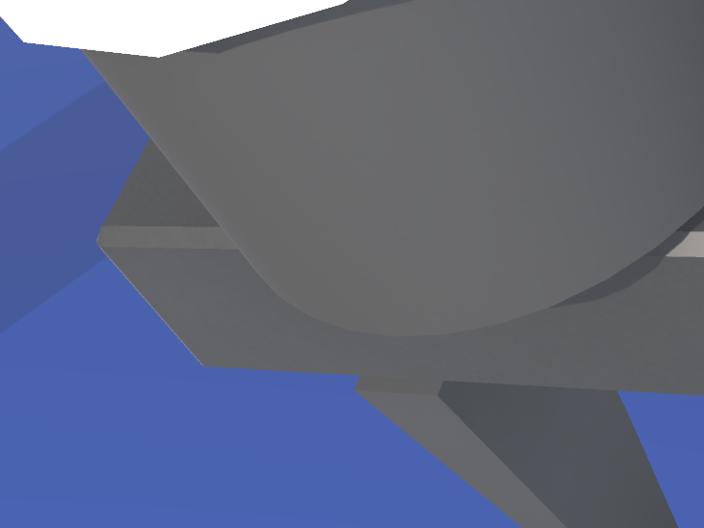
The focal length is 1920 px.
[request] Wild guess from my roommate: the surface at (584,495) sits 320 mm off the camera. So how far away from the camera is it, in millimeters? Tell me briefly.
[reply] The surface at (584,495) is at a depth of 280 millimetres.
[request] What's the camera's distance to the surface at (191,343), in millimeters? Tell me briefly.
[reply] The distance between the lens and the surface at (191,343) is 254 millimetres.
